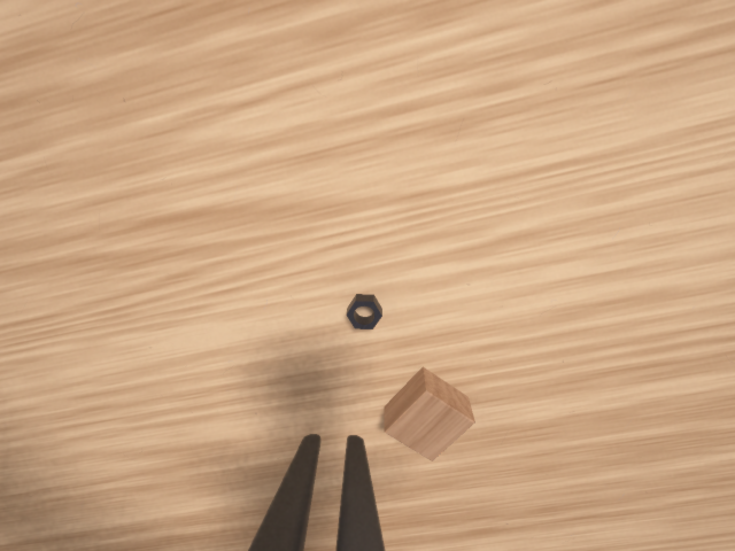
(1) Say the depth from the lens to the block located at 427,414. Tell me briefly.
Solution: I'd estimate 0.268 m.
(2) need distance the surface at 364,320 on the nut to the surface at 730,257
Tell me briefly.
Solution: They're about 0.217 m apart.
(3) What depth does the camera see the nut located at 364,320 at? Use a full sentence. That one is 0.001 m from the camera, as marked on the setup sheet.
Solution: About 0.268 m, going by the photo. Is 0.001 m a typo?
